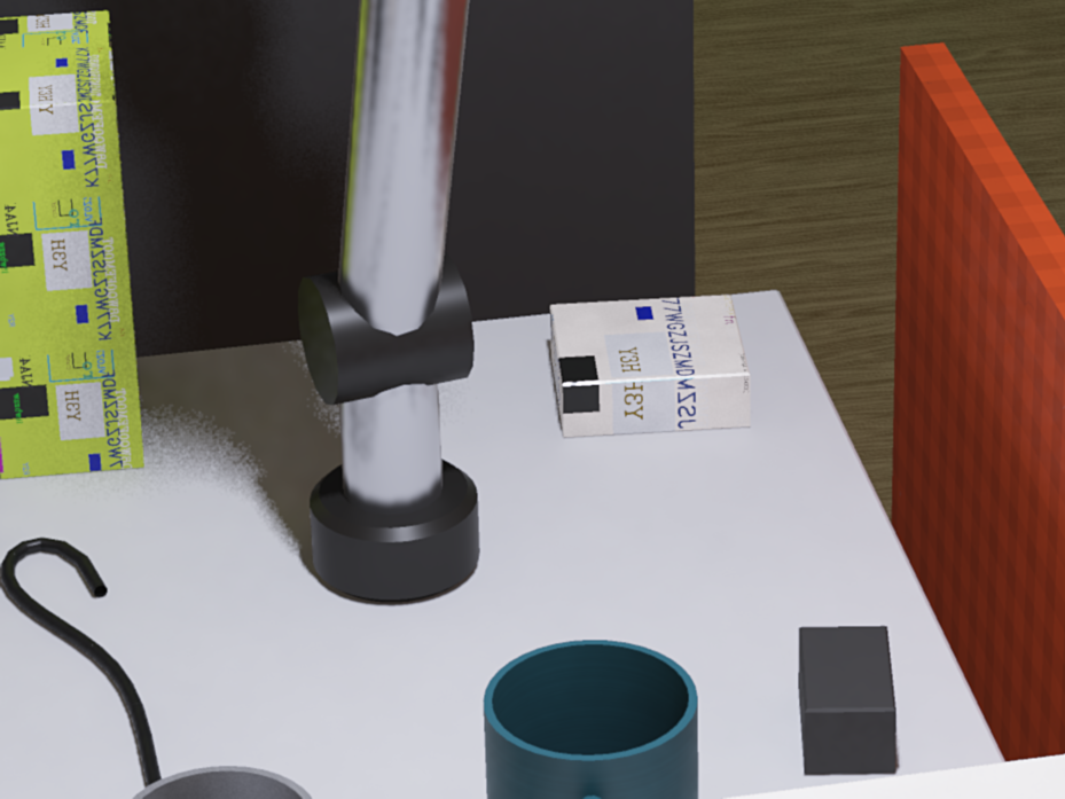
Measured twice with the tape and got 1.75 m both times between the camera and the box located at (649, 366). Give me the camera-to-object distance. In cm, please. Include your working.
Depth ≈ 175.0 cm (your figure)
Answer: 175.0 cm
